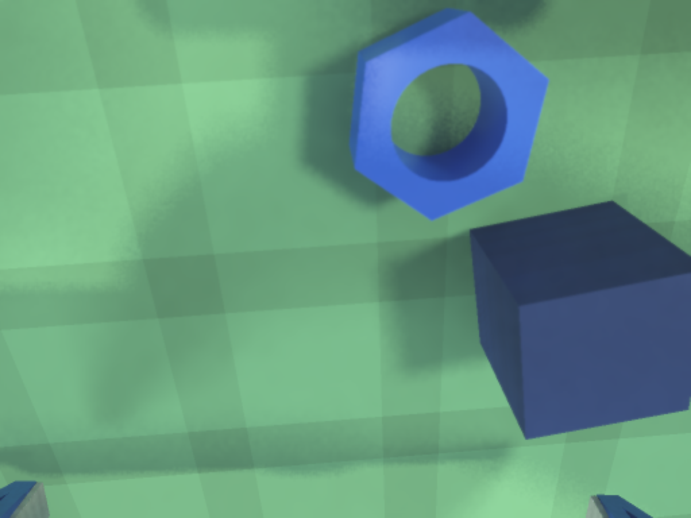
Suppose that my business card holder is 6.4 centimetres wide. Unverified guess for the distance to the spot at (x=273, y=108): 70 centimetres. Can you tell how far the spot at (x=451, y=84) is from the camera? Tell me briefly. Along the camera's viewing axis, the spot at (x=451, y=84) is 8.6 centimetres out.
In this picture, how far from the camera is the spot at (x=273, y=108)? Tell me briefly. The z-distance from the camera to the spot at (x=273, y=108) is 8.6 centimetres.
